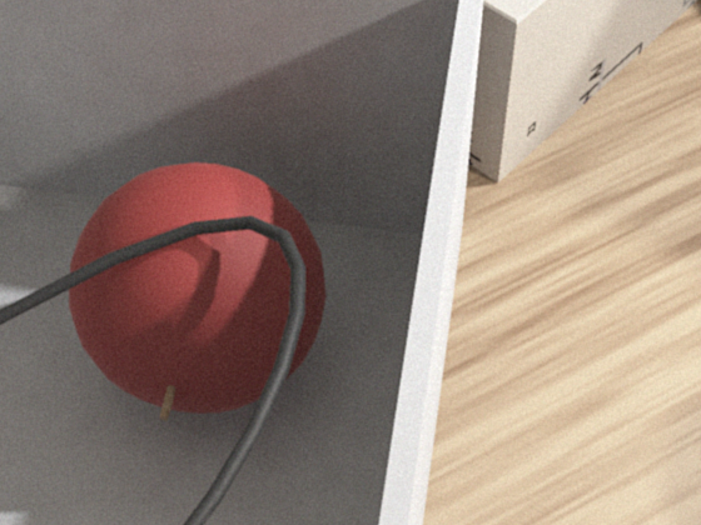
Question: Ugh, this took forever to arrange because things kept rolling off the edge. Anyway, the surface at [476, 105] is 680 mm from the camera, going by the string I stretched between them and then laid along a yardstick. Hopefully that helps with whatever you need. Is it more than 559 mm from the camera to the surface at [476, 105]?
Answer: yes

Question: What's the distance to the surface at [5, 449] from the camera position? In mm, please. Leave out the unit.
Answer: 616

